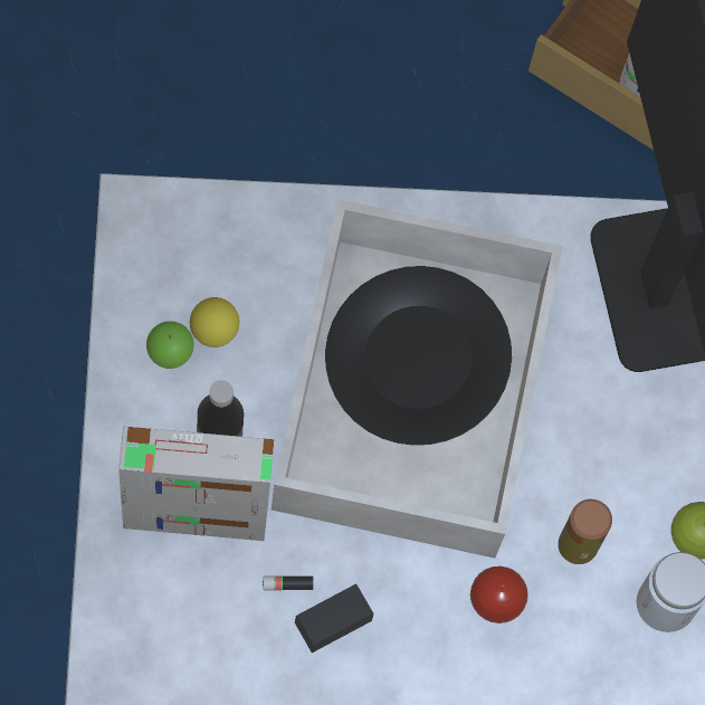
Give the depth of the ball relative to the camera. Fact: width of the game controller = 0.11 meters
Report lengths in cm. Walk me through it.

Physical size ≈ 6.4 cm
Endpoints: (190, 322), (238, 322)
Apparent size = 238 − 190 = 48 px
Focal length ≈ 2840 px
Depth = focal length × physical size / apparent size = 2840 × 6.4 / 48 = 378.7 cm
